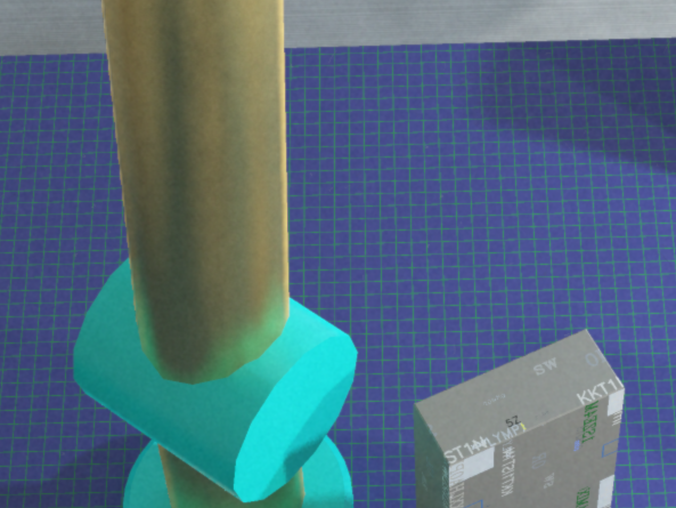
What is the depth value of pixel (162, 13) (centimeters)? 89 centimeters
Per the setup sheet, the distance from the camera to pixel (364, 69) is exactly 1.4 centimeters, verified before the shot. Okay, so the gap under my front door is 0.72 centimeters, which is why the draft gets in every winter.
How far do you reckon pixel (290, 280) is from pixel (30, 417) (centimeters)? 17 centimeters
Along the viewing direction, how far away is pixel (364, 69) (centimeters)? 1.4 centimeters can't be right. It looks like about 145 centimeters.
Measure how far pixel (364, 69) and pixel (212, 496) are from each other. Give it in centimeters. 38 centimeters
